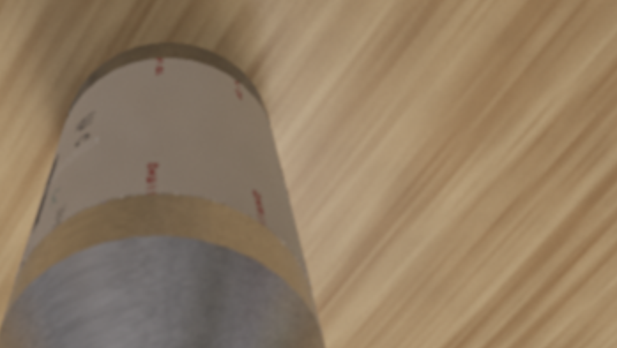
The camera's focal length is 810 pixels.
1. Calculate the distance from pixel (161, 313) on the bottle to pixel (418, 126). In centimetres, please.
approximately 15 centimeters
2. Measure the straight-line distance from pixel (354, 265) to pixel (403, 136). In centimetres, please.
approximately 5.1 centimeters
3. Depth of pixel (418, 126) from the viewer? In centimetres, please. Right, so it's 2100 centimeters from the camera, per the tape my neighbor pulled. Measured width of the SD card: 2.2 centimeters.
About 27 centimeters, going by the photo. Is 2100 centimeters a typo?
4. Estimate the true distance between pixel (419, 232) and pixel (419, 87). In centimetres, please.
approximately 5.3 centimeters
